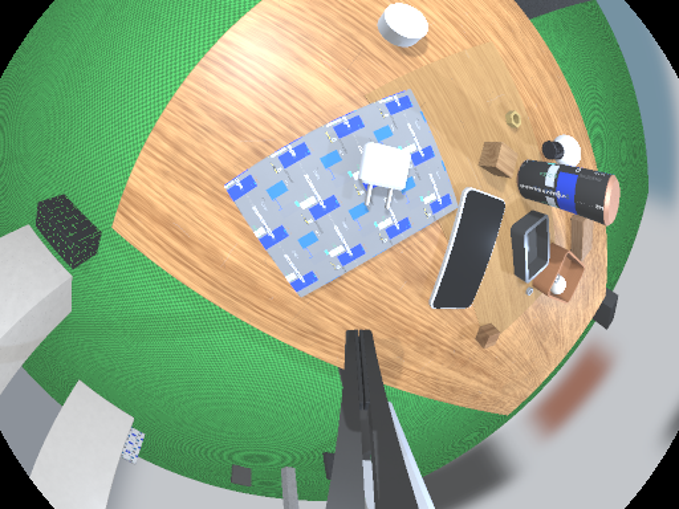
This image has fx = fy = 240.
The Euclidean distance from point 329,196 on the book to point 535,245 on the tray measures 32cm.
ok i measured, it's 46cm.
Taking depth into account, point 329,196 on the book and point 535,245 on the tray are 46cm apart.
